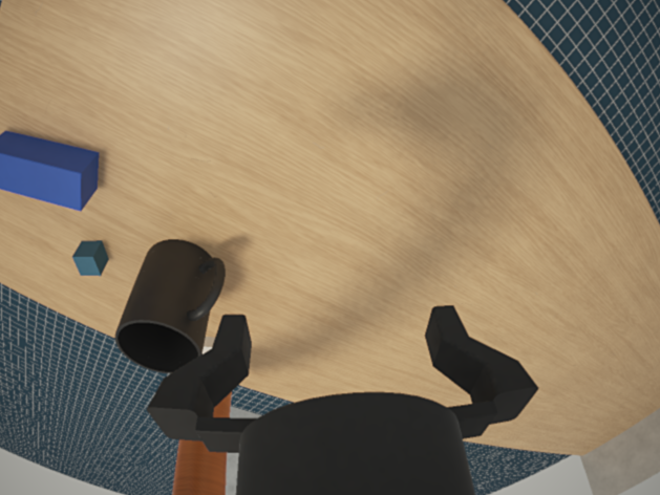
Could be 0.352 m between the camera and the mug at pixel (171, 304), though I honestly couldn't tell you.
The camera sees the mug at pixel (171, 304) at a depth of 0.332 m.
